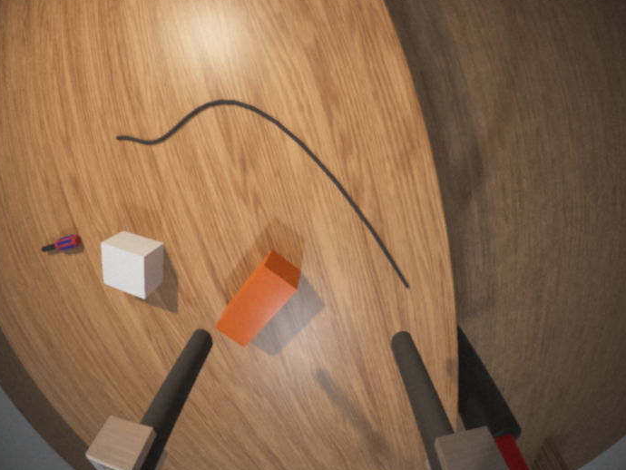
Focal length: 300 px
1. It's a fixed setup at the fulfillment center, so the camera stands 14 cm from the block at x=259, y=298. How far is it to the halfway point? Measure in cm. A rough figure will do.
7 cm
